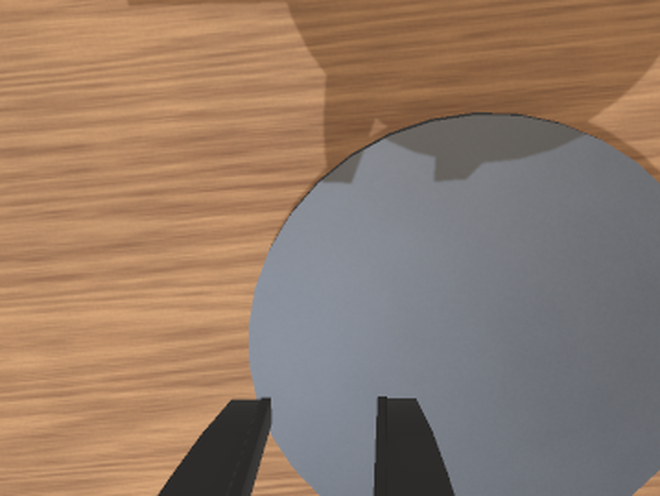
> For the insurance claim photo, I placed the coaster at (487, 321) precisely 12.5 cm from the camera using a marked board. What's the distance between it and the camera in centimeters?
Based on your figure, 12.5 cm.
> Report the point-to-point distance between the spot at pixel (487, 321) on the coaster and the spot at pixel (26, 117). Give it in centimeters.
It comes to 8 cm.
